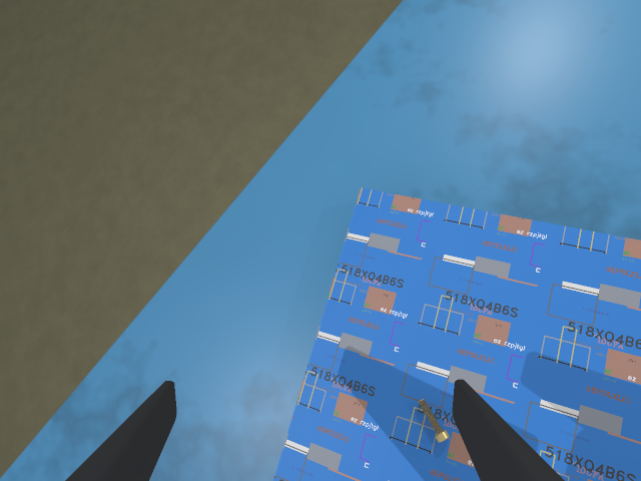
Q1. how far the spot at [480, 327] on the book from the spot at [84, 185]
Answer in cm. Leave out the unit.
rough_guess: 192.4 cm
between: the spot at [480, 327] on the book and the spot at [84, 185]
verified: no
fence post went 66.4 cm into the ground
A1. 149.5

